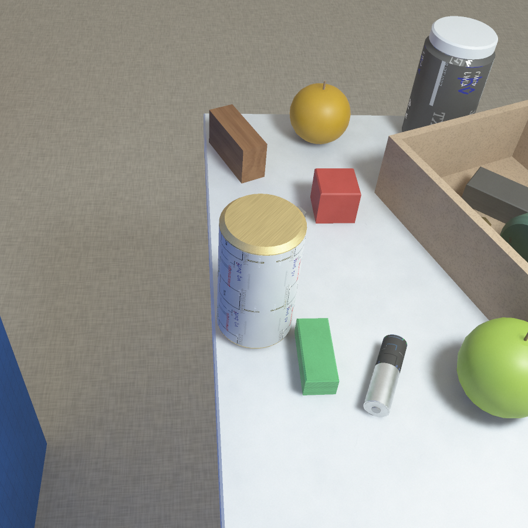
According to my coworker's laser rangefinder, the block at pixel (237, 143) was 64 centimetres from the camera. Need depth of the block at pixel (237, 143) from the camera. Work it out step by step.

Distance = 64.0 cm (from the question)
There's nothing to calculate: the depth is 64.0 cm.
